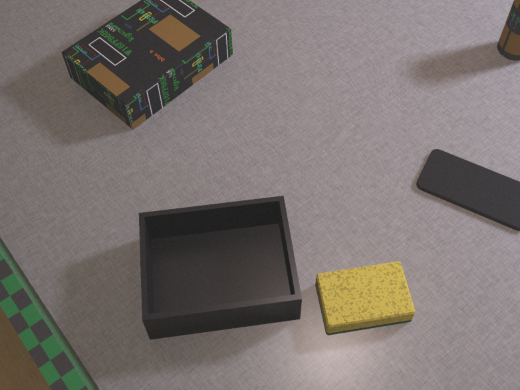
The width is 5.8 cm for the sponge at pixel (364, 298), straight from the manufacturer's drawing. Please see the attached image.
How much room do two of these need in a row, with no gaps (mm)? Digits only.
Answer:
116
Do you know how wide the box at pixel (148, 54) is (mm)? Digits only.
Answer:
169
